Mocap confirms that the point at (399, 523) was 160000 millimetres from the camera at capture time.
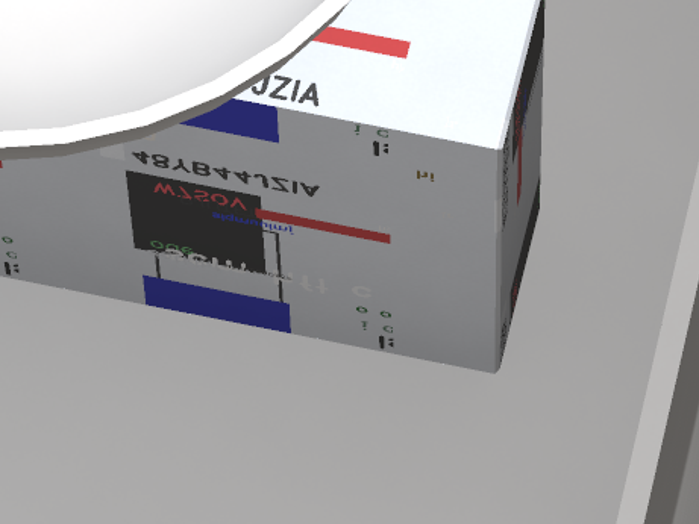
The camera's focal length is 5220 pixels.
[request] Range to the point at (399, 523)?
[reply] That 160000 millimetres doesn't fit this picture. I'd estimate 994 millimetres.
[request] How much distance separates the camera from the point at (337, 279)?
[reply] Approximately 985 millimetres.
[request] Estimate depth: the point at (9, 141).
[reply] Looks like 880 millimetres.
